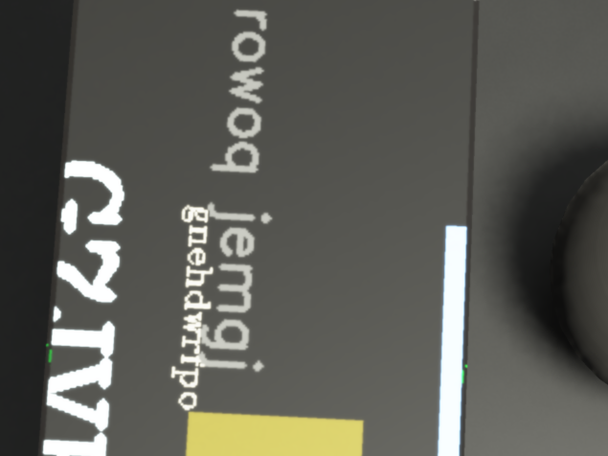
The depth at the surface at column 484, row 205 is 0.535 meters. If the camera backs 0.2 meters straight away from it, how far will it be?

0.735 meters.

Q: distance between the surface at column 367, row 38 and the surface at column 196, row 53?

About 0.02 meters.

